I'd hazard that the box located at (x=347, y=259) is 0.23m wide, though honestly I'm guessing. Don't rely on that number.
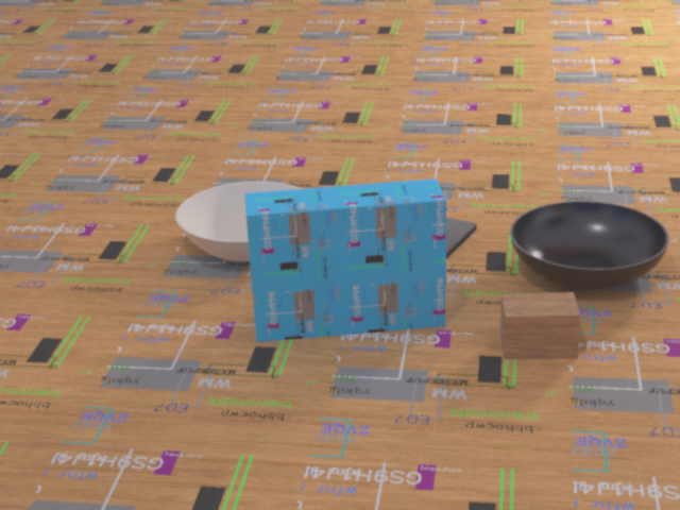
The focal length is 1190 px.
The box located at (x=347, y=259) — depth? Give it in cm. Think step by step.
Real size ≈ 21.9 cm
Opposite edges: (251, 267), (446, 252)
Size in pixels = √((446 − 251)² + (267 − 252)²) = 196 px
Distance = focal length × real size / size in pixels = 1190 × 21.9 / 196 = 133.0 cm
